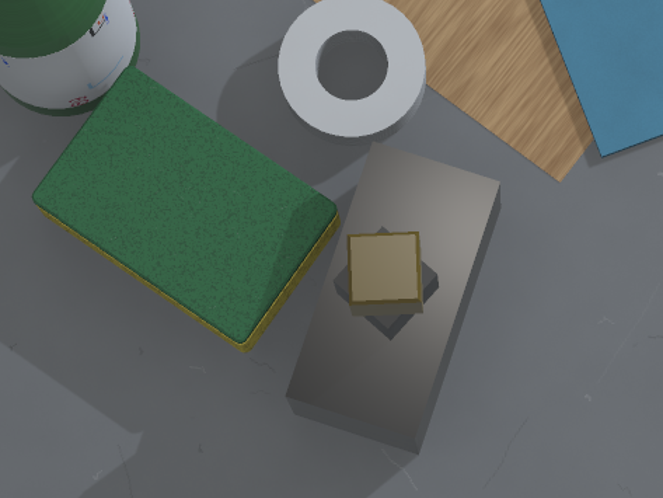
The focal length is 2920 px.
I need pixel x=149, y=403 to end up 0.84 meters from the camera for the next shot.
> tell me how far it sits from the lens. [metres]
1.274
